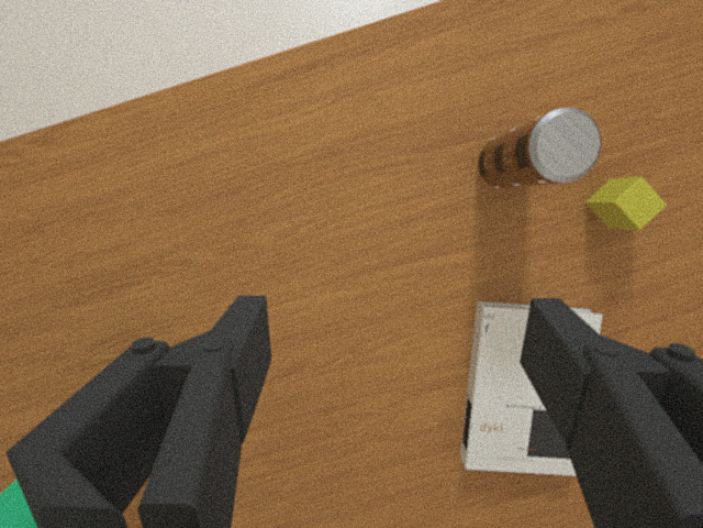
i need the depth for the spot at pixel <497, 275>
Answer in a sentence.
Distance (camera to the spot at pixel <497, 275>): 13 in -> The depth of the spot at pixel <497, 275> is 13 in.
